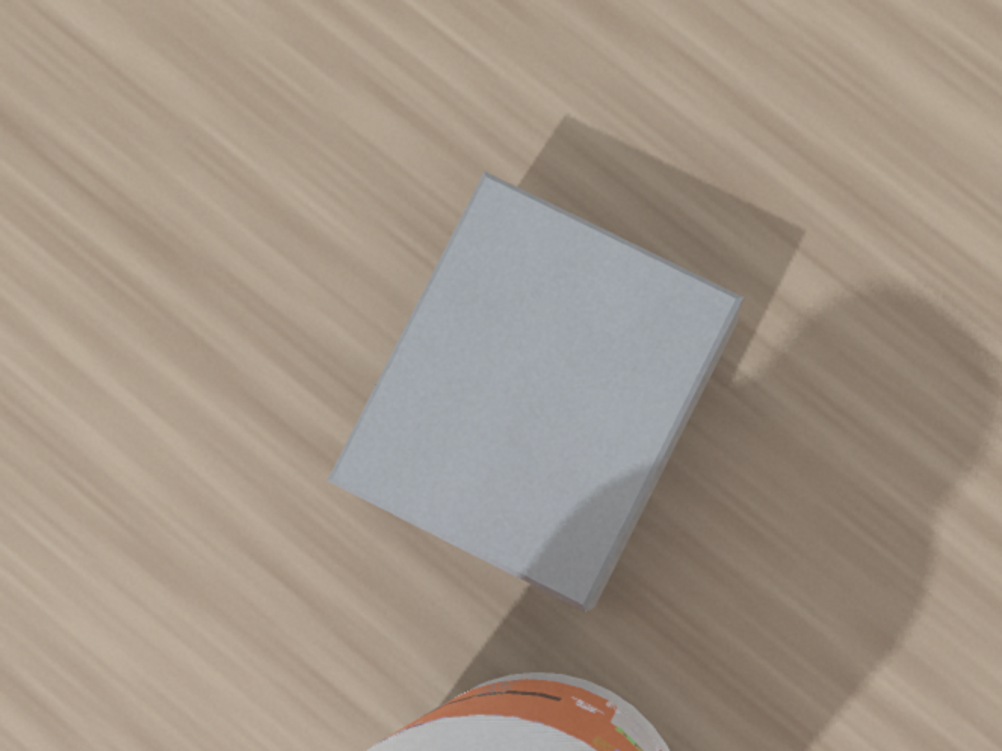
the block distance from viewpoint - 22 centimeters
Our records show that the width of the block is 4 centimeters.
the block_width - 4 centimeters
